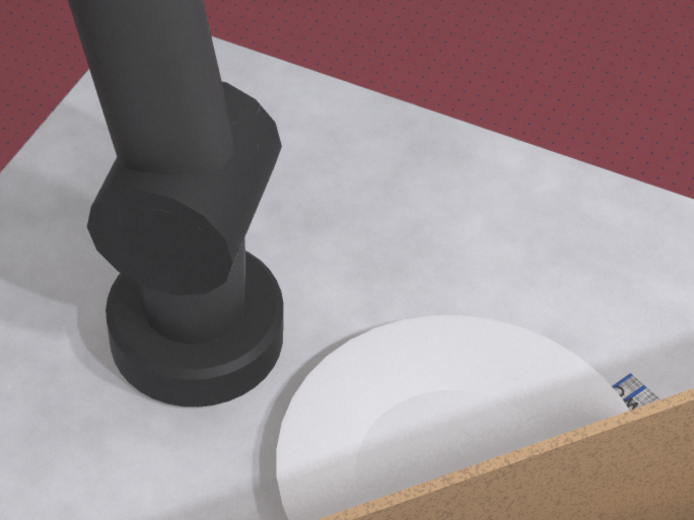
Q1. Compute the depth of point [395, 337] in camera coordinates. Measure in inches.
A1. 32.9in.

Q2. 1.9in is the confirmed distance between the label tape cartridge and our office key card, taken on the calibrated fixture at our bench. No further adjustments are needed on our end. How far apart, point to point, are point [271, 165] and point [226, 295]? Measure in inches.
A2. 3.1in.

